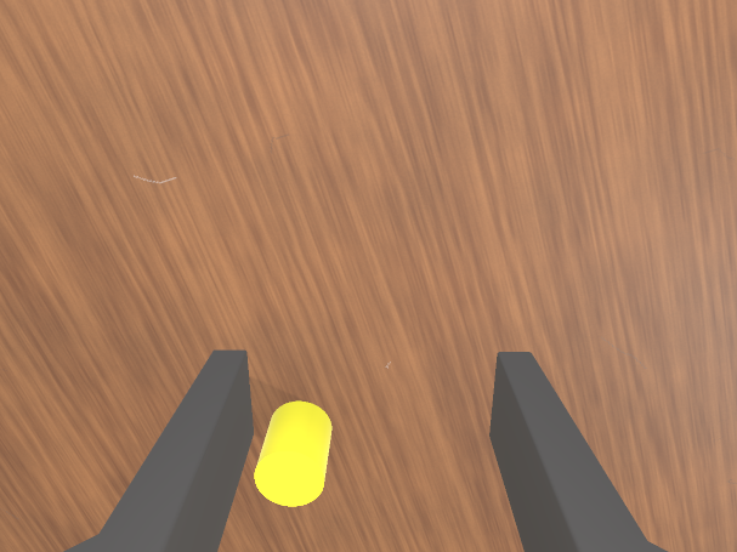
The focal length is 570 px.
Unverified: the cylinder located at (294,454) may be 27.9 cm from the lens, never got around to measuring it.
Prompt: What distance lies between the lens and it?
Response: 25 cm.

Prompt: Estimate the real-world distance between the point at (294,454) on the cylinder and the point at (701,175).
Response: 20.7 cm.

